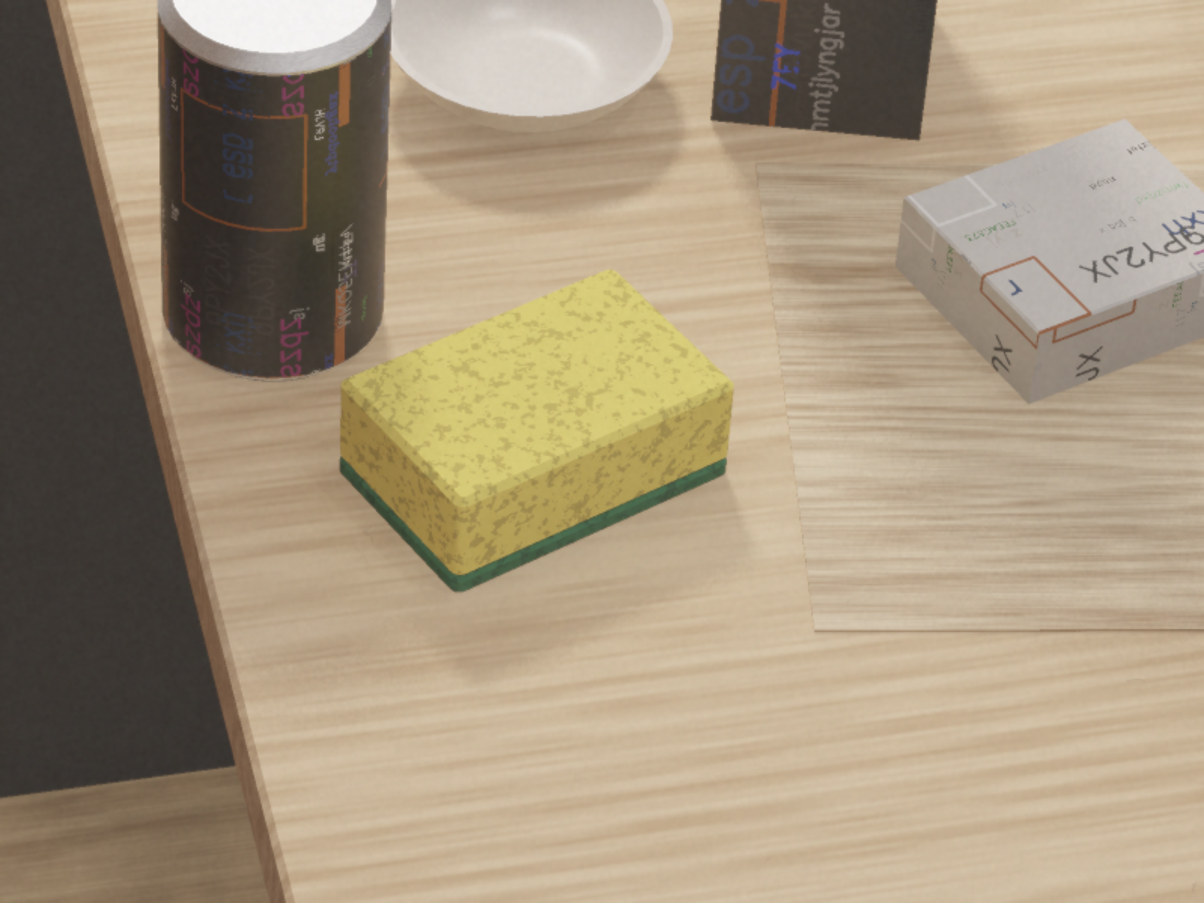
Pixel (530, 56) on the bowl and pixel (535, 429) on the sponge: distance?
21 cm.

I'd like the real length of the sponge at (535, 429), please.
10 cm.

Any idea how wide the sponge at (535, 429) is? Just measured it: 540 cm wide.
540 cm can't be right. It looks like about 7 cm.

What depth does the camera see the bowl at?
148 cm.

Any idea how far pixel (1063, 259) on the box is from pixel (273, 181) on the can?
24 cm.

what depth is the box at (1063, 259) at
138 cm.

